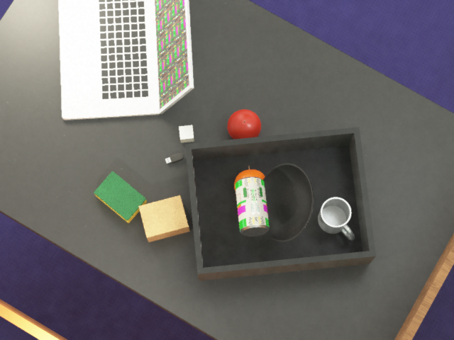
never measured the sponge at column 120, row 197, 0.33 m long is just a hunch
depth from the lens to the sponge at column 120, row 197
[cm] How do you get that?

Physical span ≈ 10.7 cm
Edges: (103, 182), (137, 211)
Span in the image = √((137 - 103)² + (211 - 182)²) = 45 px
Focal length ≈ 1150 px
Distance from the camera = focal length · physical span / span in the image = 1150 · 10.7 / 45 = 273.4 cm
